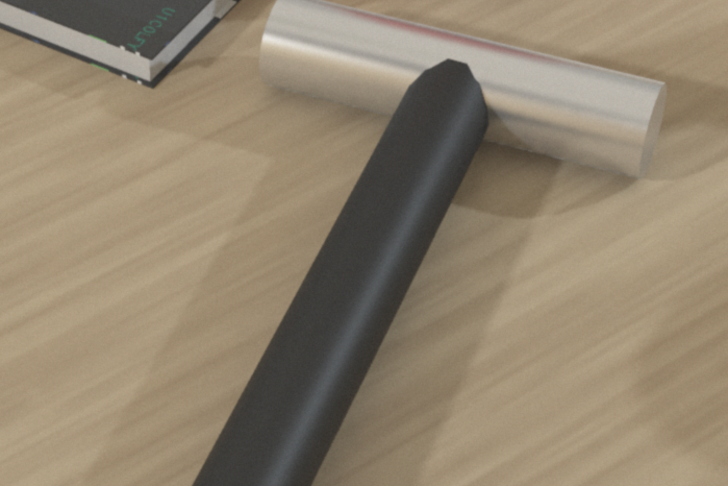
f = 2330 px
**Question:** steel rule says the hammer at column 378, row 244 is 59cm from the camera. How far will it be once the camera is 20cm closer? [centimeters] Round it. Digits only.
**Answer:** 39

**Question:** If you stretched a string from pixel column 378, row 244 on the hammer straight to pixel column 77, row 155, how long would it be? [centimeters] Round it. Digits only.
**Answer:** 11

